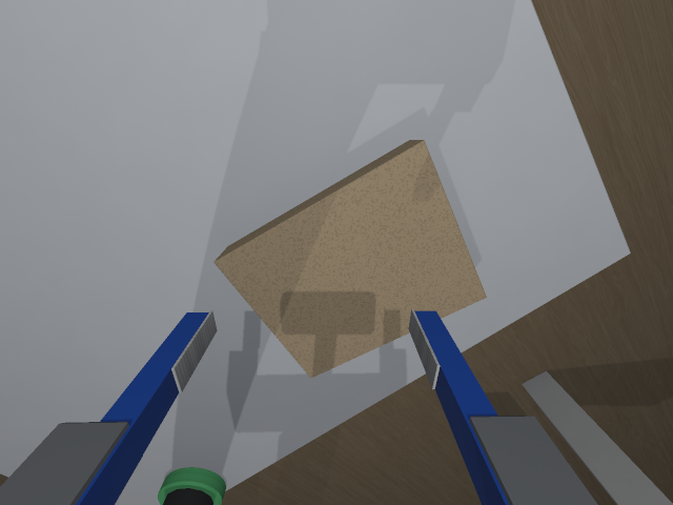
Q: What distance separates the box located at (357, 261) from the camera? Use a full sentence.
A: Relative to the camera, the box located at (357, 261) sits at a depth of 22.9 cm.
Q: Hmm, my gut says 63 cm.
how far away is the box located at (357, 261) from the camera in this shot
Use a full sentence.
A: The depth of the box located at (357, 261) is 22.9 cm.
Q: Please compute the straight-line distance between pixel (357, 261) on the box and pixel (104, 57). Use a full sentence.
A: The 3D distance between pixel (357, 261) on the box and pixel (104, 57) comes to 24.4 cm.
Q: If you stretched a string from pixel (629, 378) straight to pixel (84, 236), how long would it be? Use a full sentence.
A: A straight line from pixel (629, 378) to pixel (84, 236) would be 225.9 cm long.
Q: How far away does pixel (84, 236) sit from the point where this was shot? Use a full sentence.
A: Measured from the camera, pixel (84, 236) is 24.9 cm away.
